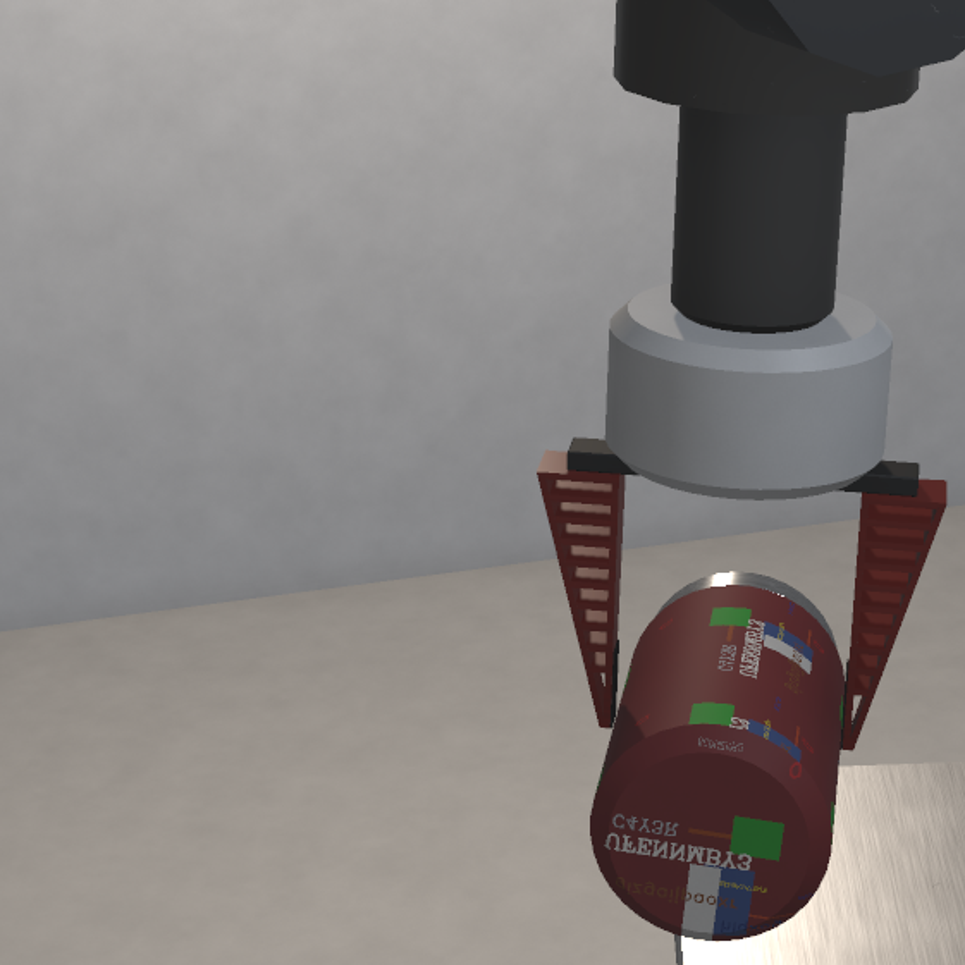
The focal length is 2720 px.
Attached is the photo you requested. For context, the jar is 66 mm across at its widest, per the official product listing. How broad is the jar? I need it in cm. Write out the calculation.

Actual size = 6.6 cm, as given
There's nothing to calculate: the width is 6.6 cm.
